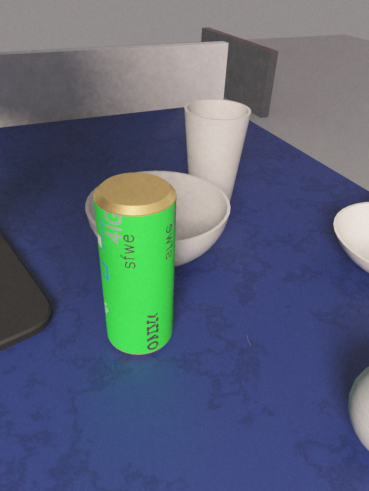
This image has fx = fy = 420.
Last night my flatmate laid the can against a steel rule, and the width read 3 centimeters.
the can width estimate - 3 centimeters.
